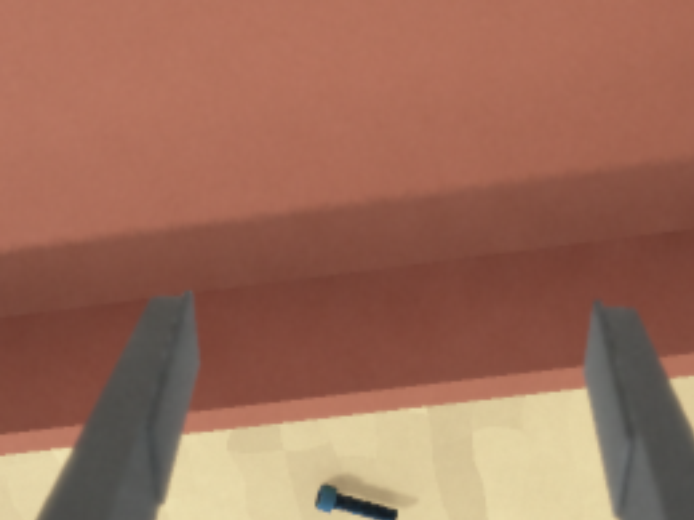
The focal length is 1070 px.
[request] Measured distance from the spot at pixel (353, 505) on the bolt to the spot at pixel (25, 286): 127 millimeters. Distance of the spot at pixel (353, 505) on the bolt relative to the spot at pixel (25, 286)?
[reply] 127 millimeters.
